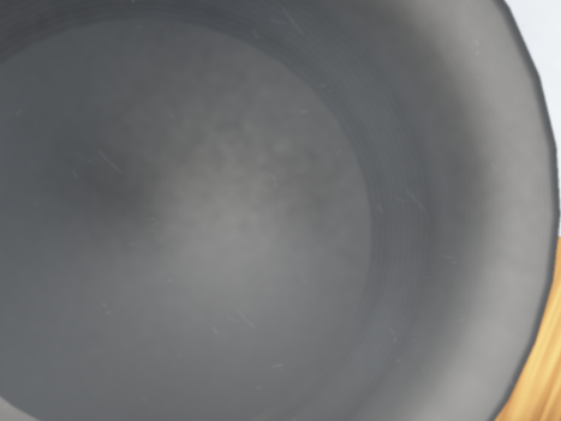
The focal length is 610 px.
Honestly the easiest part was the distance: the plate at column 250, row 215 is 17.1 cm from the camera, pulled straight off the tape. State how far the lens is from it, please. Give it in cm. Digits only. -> 17.1
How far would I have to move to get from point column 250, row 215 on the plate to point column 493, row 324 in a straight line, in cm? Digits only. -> 7.6
